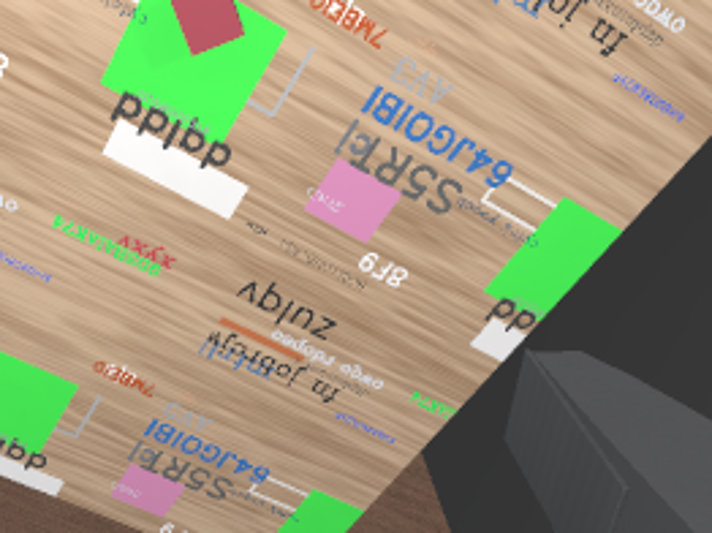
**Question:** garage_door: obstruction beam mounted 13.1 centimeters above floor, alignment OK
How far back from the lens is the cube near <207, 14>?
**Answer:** 34.8 centimeters

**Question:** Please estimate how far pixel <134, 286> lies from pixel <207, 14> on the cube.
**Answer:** 17.4 centimeters

